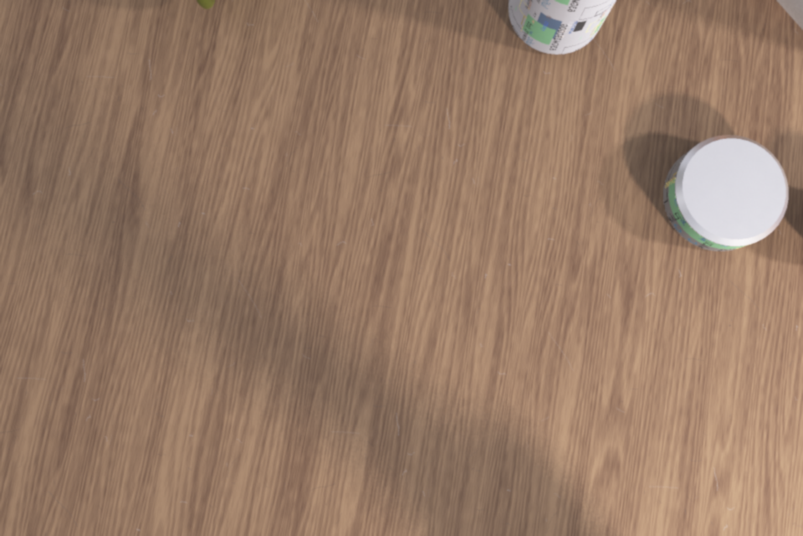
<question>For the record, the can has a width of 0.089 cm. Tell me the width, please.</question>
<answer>About 0.089 meters, going by the photo. Is 0.089 cm a typo?</answer>
